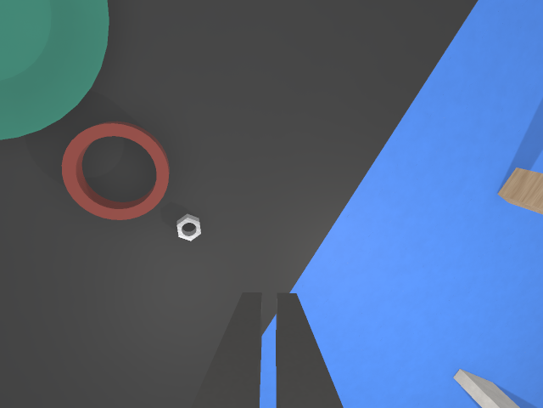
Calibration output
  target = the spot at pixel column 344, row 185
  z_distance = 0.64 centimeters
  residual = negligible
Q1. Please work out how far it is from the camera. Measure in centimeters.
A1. About 44.4 centimeters, going by the photo. Is 0.64 centimeters a typo?

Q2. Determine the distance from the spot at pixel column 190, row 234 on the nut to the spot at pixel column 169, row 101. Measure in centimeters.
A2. 15.1 centimeters.

